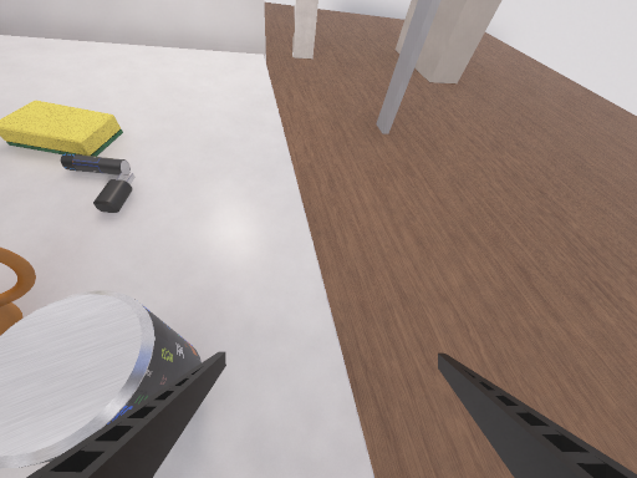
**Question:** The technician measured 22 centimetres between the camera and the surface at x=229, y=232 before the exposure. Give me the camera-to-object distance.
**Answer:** 22 centimetres from the camera.

